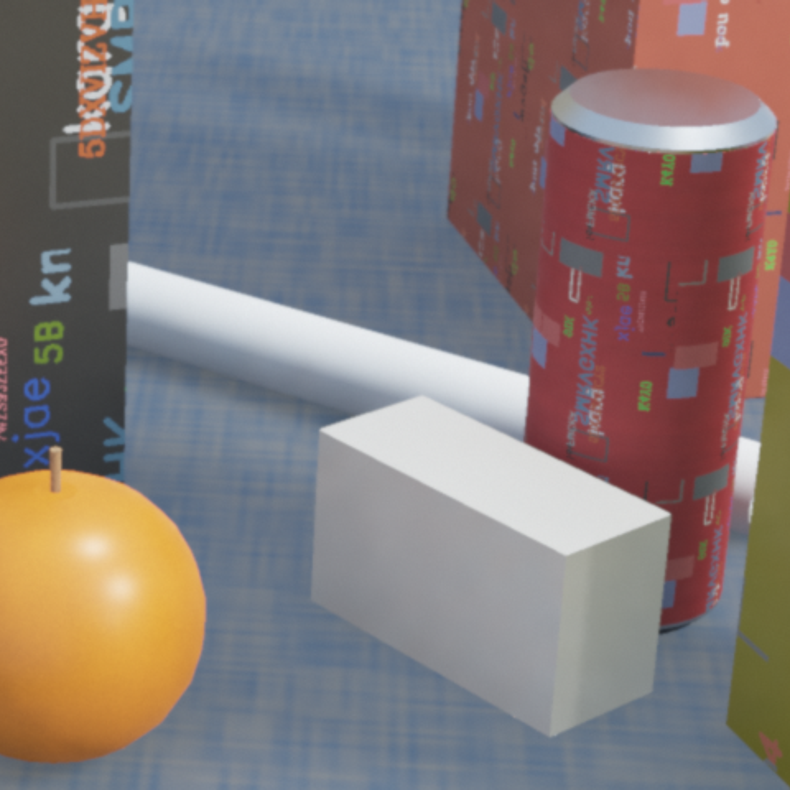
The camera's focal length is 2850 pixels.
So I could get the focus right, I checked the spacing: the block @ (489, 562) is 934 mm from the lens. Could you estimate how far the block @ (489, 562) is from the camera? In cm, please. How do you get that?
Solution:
Depth = 93.4 cm (your figure)
Answer: 93.4 cm
